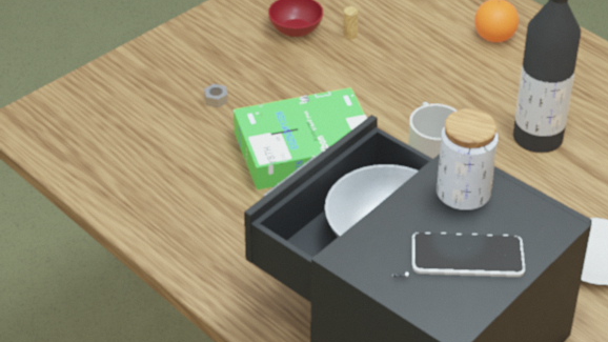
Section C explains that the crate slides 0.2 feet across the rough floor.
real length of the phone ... 0.5 feet
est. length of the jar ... 0.5 feet
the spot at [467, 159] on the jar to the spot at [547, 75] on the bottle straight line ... 1.5 feet
